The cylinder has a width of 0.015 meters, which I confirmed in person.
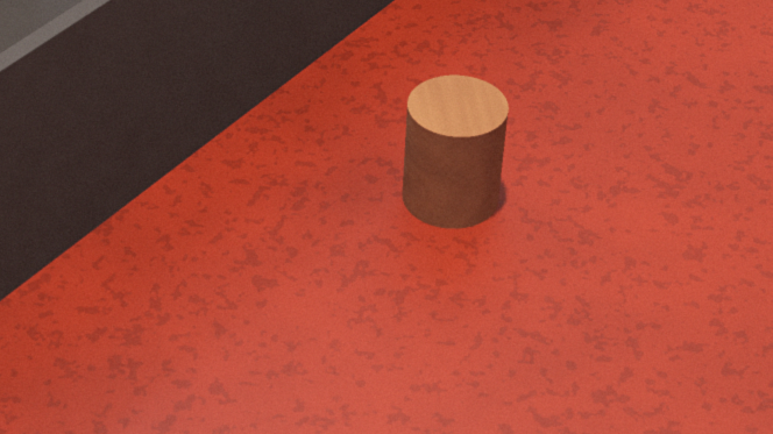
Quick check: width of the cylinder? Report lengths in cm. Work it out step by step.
Actual size ≈ 1.5 cm (from the question)
No estimate is needed, so the answer is 1.5 cm.
